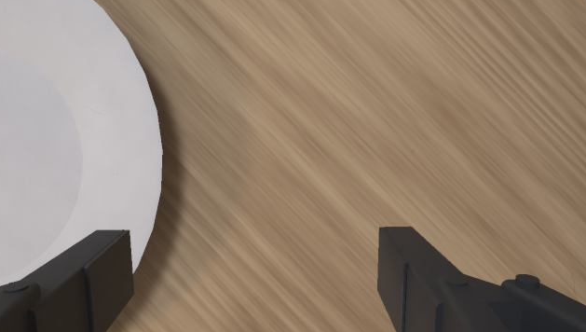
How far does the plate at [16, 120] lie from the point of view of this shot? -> 9.1 inches
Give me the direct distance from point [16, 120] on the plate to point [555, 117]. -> 10.9 inches
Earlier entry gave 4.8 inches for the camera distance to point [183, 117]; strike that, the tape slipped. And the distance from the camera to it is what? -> 9.1 inches
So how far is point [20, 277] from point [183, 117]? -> 4.6 inches
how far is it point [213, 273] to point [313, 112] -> 3.8 inches
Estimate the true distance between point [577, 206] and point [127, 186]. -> 8.9 inches
